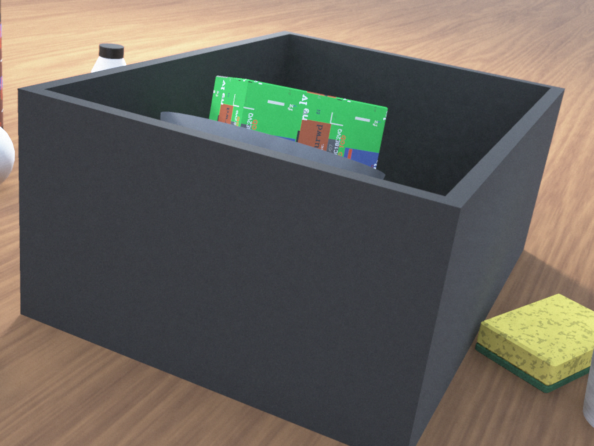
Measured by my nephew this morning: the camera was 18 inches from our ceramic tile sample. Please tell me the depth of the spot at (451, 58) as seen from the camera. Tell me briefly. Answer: 71.7 inches.
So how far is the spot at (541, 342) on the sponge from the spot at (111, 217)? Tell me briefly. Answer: Somewhere around 12.8 inches.
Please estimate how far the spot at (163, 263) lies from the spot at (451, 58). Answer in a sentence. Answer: It comes to 56.7 inches.
